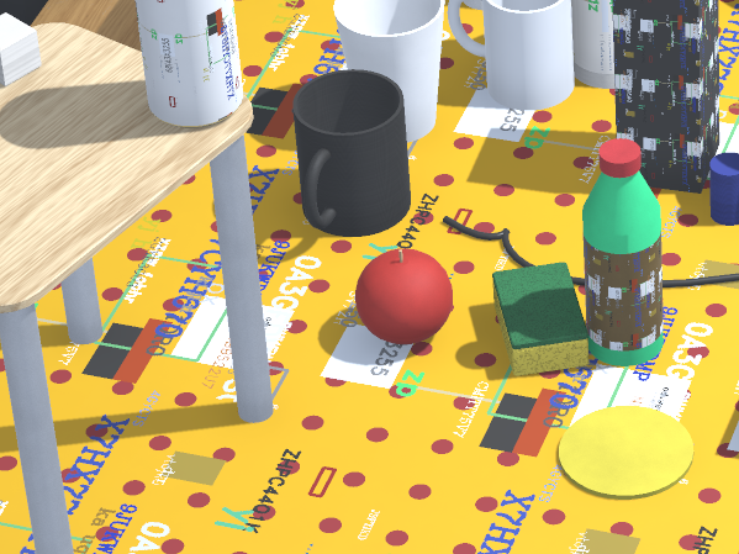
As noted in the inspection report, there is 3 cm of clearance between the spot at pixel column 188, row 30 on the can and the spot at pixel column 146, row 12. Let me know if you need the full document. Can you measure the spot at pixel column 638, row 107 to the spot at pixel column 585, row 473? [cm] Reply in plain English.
34 cm

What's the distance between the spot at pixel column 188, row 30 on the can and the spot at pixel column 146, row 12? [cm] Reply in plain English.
3 cm

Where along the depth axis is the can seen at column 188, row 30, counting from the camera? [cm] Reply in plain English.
The camera is 243 cm from the can seen at column 188, row 30.

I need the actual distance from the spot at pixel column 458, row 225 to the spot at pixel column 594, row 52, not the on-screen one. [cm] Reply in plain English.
Straight line: 21 cm.

